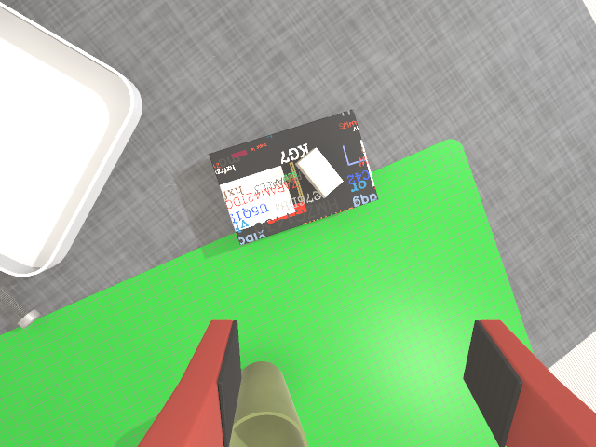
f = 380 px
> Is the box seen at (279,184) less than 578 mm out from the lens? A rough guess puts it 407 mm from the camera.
Yes.
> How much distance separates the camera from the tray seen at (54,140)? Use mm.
375 mm.
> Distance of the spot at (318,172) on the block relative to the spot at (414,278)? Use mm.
182 mm.
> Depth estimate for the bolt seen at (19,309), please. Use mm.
380 mm.
